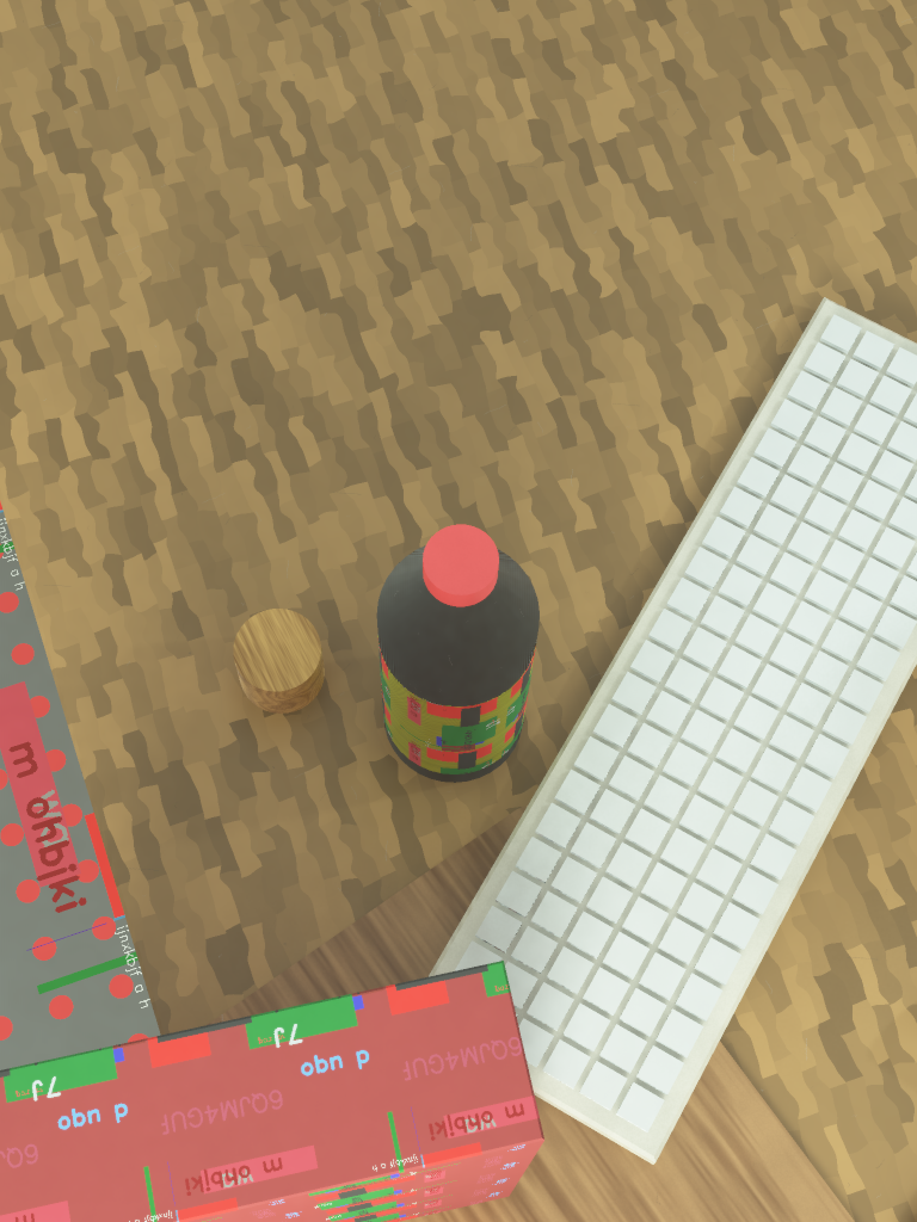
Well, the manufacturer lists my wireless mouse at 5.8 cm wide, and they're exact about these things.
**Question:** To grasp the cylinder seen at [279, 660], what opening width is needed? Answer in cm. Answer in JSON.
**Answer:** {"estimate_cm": 4.1}

